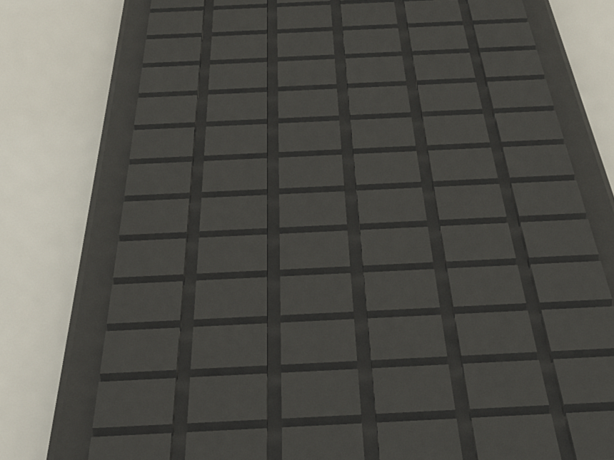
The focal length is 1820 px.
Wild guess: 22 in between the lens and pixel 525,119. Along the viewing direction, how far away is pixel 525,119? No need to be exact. About 19 in.
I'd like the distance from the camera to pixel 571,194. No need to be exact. About 17 in.
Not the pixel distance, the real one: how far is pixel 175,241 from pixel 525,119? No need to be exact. About 4 in.
